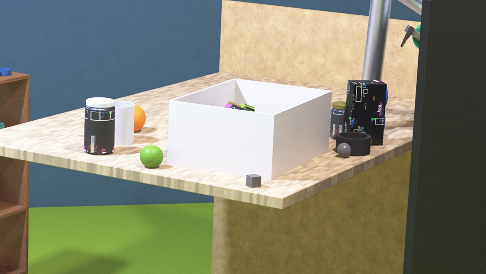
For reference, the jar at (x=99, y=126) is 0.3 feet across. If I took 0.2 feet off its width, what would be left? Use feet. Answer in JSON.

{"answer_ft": 0.1}

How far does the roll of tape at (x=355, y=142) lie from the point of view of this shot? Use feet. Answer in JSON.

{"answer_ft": 14.5}

